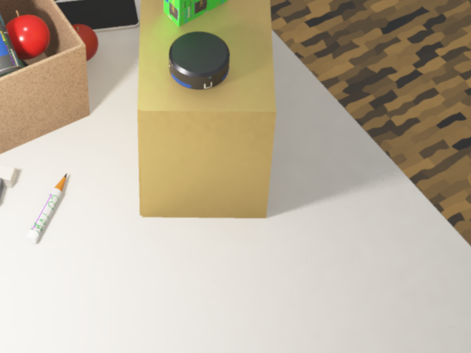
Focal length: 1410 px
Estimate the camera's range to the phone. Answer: 2.39 m
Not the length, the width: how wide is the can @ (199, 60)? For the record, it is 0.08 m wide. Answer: 0.08 m
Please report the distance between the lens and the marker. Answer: 2.03 m
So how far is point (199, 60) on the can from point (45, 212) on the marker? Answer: 0.35 m
